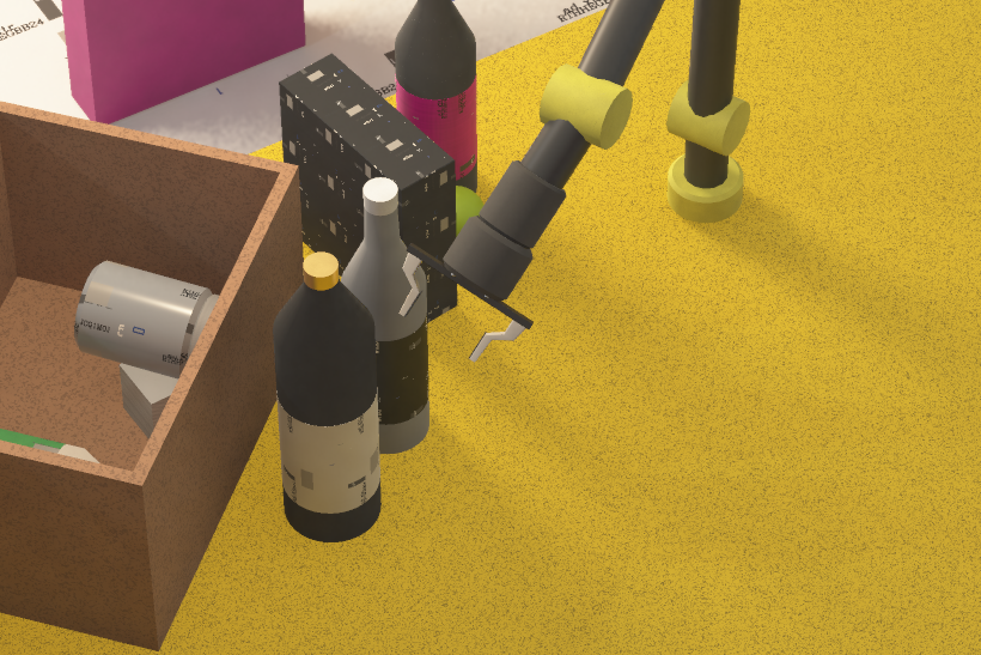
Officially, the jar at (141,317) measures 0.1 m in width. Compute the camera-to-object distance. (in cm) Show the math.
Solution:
Physical size ≈ 10.0 cm (given)
Edge pixels: (79, 301), (198, 335)
Size in the image = √((198 - 79)² + (335 - 301)²) = 124 px
Focal length ≈ 4220 px
Depth = focal length · physical size / size in the image = 4220 · 10.0 / 124 = 340.3 cm
